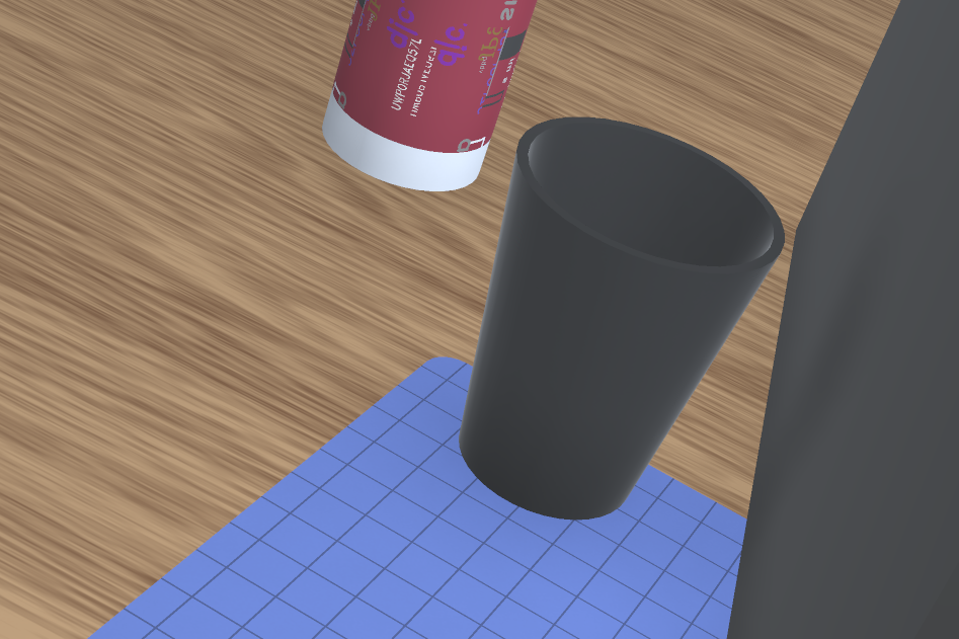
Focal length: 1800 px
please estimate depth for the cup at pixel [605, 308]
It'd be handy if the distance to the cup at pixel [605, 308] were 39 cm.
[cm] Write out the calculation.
Real span ~ 6.1 cm
Opposite edges: (486, 298), (721, 347)
Apparent span = sqrt((721 - 486)**2 + (347 - 298)**2) = 240 px
Depth = focal length * real span / apparent span = 1800 * 6.1 / 240 = 45.8 cm
